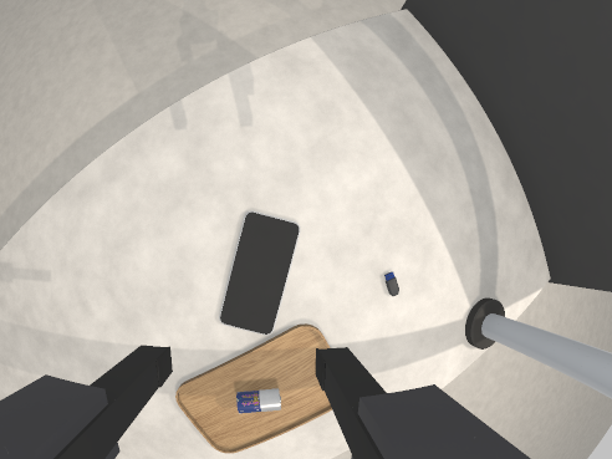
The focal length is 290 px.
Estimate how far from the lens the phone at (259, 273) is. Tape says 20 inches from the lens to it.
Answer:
20 inches
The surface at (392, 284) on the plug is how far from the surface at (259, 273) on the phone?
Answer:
about 10.2 inches
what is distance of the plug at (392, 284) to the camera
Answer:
about 21.3 inches
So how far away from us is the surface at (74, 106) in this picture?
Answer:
about 50.5 inches
